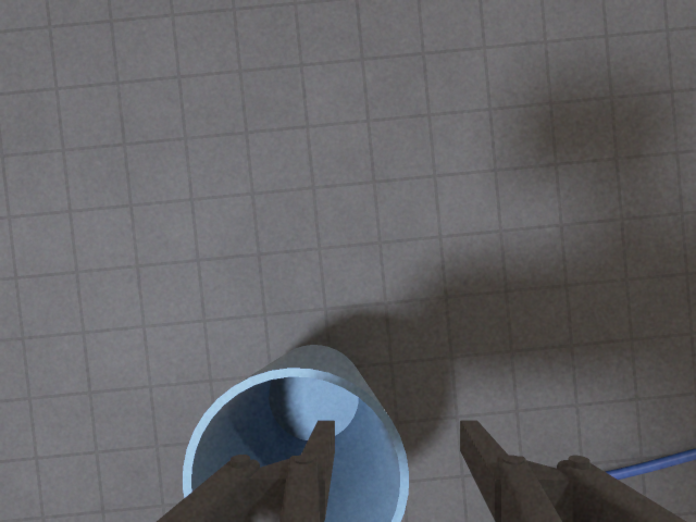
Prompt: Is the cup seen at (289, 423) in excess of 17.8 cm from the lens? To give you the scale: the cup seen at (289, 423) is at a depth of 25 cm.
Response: yes

